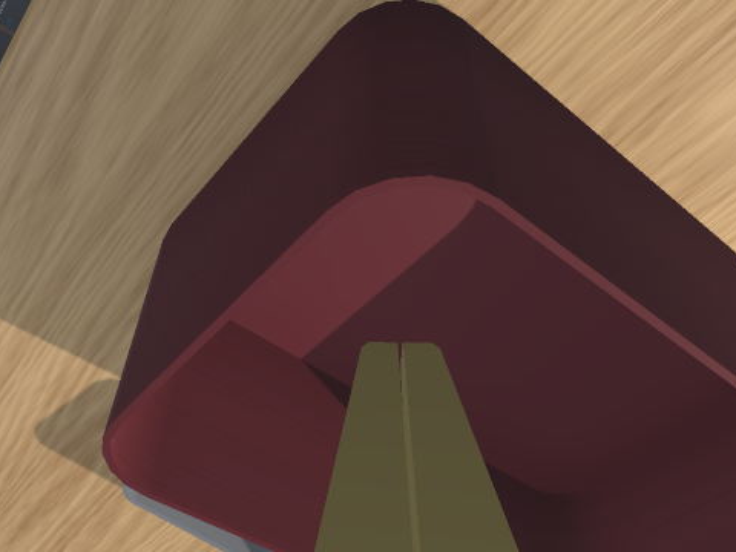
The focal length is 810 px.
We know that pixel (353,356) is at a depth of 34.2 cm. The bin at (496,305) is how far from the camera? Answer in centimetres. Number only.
32.2
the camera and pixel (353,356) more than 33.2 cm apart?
Yes.
